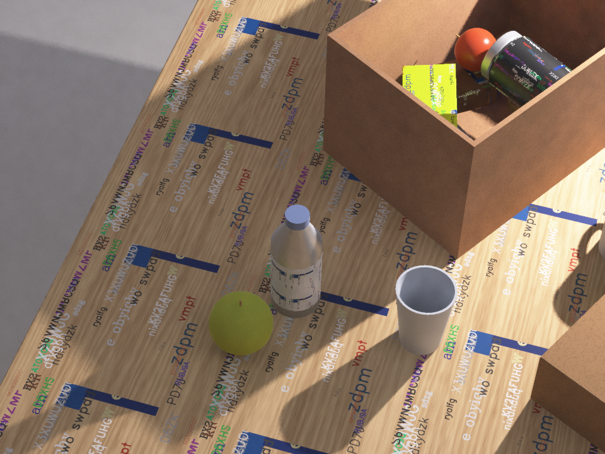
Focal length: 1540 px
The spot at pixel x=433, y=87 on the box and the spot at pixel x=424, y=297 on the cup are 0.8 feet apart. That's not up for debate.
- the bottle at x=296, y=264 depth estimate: 4.9 feet
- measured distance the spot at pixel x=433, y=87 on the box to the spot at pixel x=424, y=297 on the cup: 0.8 feet
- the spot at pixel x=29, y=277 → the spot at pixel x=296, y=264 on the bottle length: 3 feet
